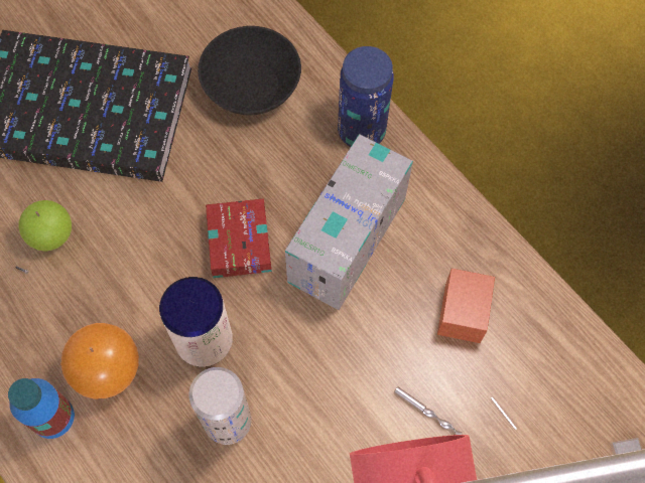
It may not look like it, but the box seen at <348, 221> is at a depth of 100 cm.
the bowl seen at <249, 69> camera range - 119.1 cm
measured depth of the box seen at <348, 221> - 100 cm
